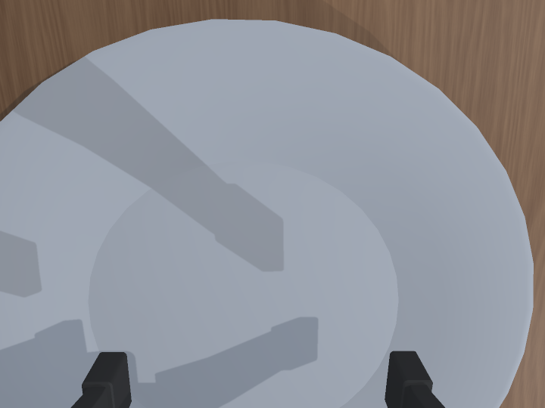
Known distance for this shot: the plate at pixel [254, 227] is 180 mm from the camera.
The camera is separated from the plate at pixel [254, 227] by 180 mm.
